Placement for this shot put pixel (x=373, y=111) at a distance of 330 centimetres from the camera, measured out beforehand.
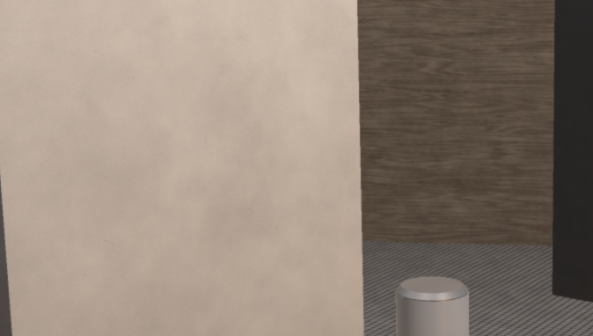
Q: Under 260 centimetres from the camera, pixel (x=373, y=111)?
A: no
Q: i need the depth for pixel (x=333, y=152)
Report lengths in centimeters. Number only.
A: 56
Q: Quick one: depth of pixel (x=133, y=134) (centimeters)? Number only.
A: 48
